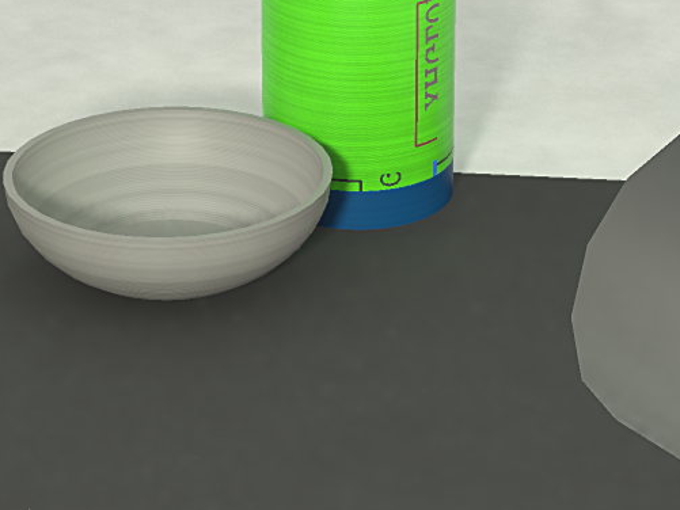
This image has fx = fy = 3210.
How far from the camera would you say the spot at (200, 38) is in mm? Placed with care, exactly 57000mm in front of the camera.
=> About 1295mm, going by the photo. Is 57000mm a typo?
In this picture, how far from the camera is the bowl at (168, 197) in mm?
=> 1135mm.
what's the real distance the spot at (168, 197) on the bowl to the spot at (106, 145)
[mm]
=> 28mm.
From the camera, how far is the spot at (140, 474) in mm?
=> 977mm.
